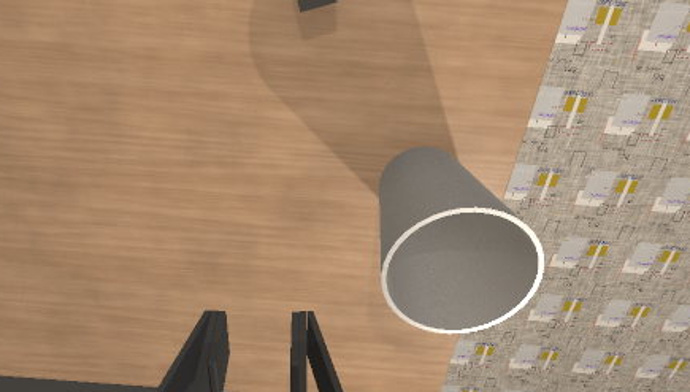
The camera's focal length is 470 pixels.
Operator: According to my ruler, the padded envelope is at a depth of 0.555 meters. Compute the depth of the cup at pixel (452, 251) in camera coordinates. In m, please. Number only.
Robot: 0.352
